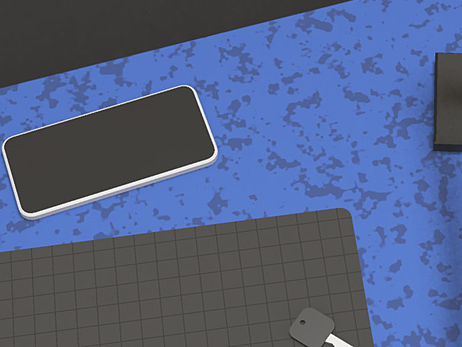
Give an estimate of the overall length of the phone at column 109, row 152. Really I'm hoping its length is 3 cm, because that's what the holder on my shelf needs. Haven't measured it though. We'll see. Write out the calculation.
Depth ≈ 125.3 cm
Edges: (11, 181), (206, 121)
Size in the image = √((206 − 11)² + (181 − 121)²) = 204 px
Focal length ≈ 1590 px
Real size = depth × size in the image / focal length = 125.3 × 204 / 1590 = 16.1 cm
